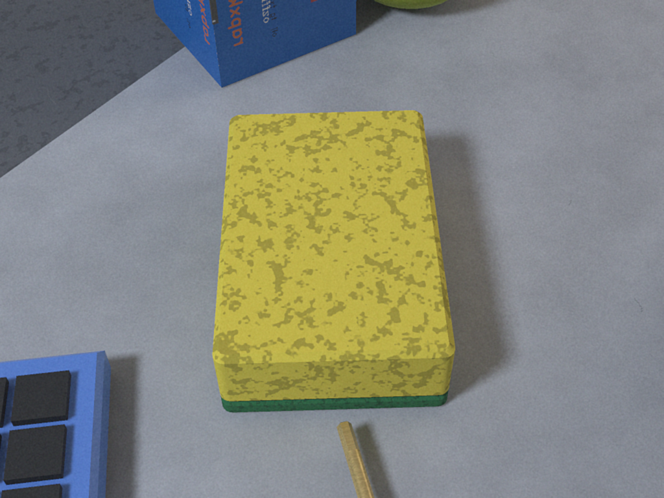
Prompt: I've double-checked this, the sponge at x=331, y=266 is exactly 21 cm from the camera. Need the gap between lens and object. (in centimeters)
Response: 21 cm

